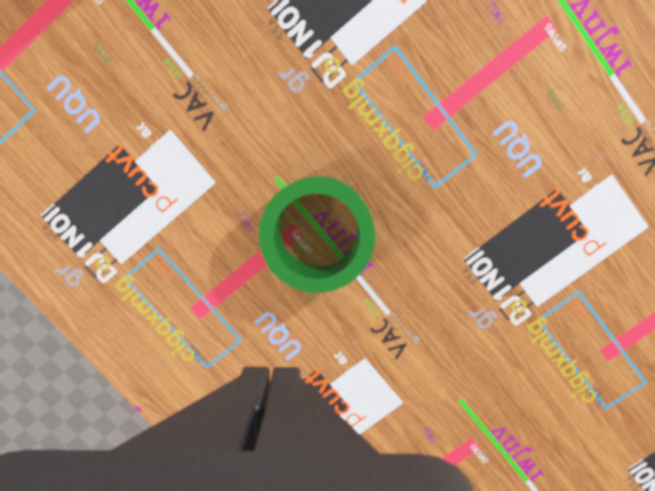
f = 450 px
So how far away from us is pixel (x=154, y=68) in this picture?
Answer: about 41.5 centimetres
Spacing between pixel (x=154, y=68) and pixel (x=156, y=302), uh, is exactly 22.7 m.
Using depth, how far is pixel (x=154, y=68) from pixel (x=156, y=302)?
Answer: 22.7 m can't be right. It looks like about 22.7 centimetres.
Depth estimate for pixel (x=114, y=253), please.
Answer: about 44.9 centimetres
